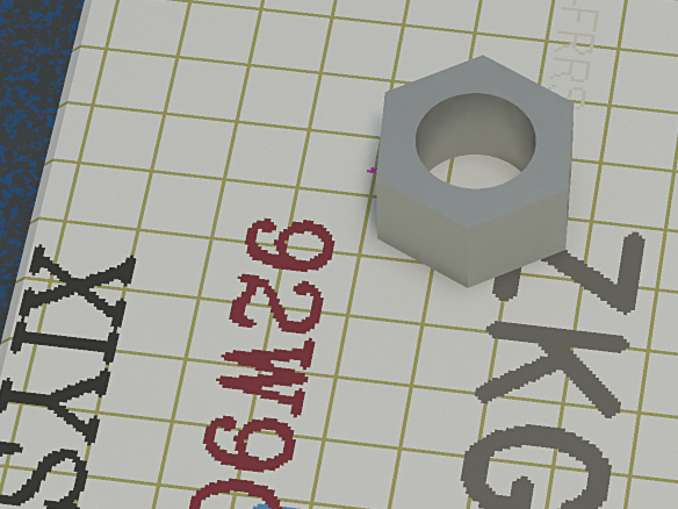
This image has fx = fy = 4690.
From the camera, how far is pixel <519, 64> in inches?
Depth: 38.7 inches.
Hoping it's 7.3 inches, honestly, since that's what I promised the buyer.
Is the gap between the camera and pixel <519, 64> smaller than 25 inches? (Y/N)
N
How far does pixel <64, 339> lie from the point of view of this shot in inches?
Estimated at 37.1 inches.
